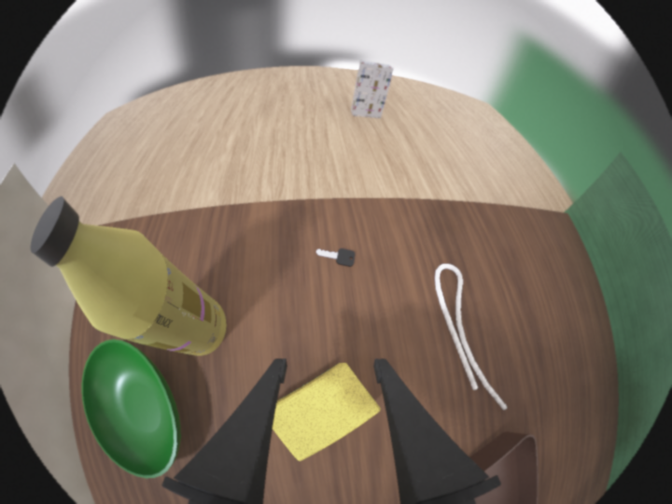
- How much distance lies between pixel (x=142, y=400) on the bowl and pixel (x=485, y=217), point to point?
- Roughly 0.56 m.
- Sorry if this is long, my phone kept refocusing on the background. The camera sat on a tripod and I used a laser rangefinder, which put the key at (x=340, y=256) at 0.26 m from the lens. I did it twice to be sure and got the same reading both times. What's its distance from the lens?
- 0.26 m.
